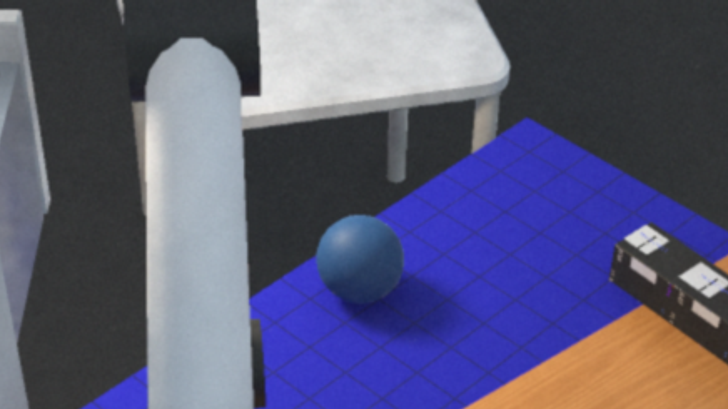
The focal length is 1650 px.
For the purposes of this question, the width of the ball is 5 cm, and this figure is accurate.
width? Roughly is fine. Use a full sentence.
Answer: Edge to edge, the ball spans 5 cm.
